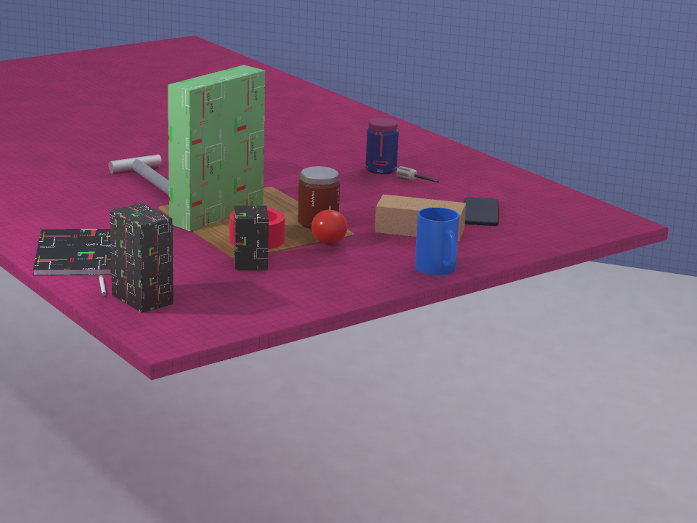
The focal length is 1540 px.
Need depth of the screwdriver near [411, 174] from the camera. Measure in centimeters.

326 centimetres

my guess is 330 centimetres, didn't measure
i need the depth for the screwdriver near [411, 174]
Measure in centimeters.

326 centimetres

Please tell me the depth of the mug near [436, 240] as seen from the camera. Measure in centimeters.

276 centimetres

